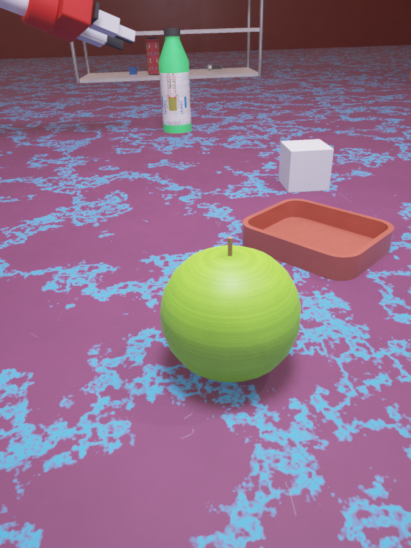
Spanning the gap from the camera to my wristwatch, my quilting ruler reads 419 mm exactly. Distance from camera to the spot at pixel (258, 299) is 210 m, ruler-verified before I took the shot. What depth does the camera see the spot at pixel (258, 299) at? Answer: Roughly 211 mm. The 210 m figure must have the wrong number or unit.
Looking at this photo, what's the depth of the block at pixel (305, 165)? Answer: 511 mm.
